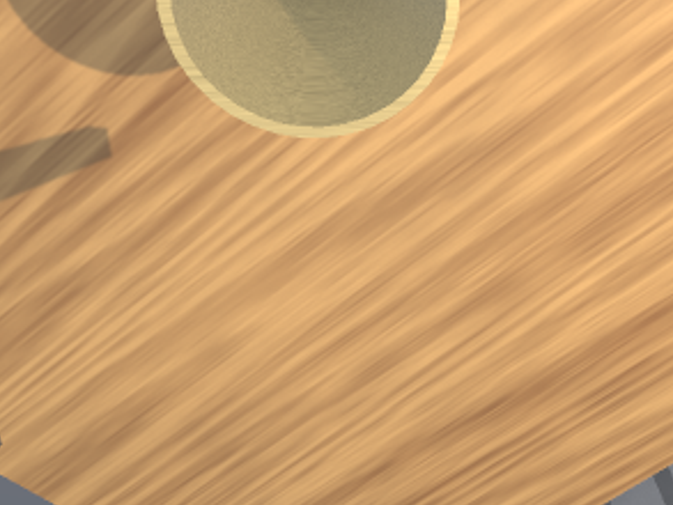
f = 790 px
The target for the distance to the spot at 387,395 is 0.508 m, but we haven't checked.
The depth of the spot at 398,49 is 0.205 m.
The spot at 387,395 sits 0.391 m from the camera.
